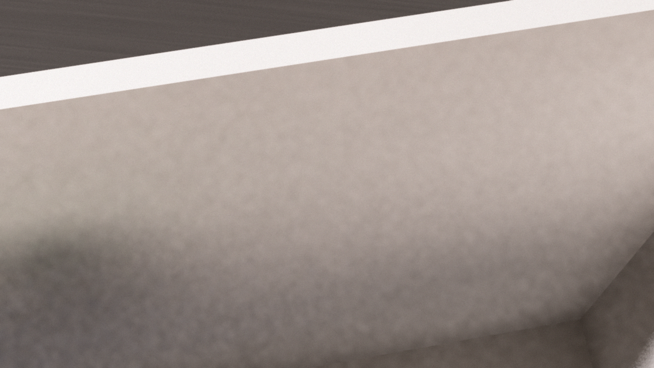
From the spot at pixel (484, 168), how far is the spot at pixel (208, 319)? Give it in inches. It comes to 3.7 inches.
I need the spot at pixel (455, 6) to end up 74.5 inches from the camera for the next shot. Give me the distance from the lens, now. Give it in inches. 24.3 inches from the camera.
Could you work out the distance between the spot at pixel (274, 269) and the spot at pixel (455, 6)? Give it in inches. roughly 6.4 inches
